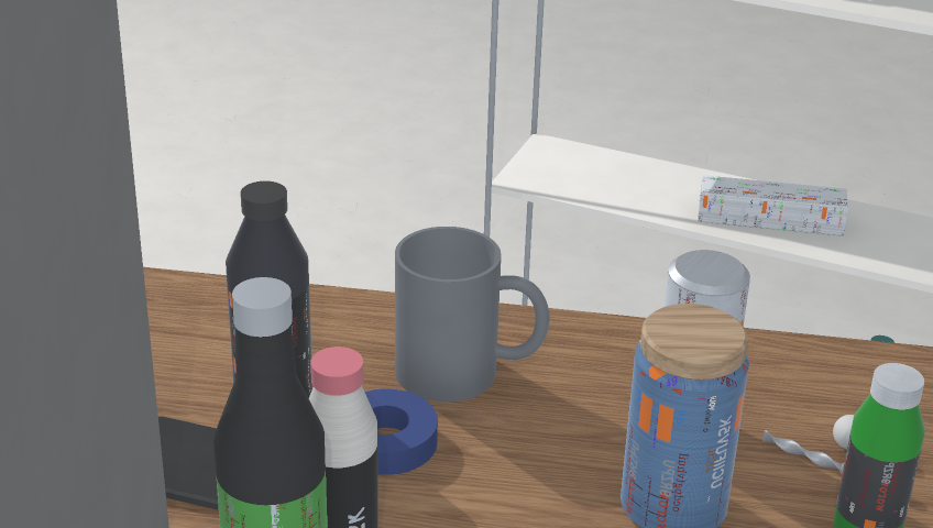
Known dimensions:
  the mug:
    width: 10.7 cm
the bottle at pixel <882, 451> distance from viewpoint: 95 cm.
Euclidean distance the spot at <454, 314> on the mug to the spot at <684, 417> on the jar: 20.2 cm.
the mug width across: 10.7 cm.
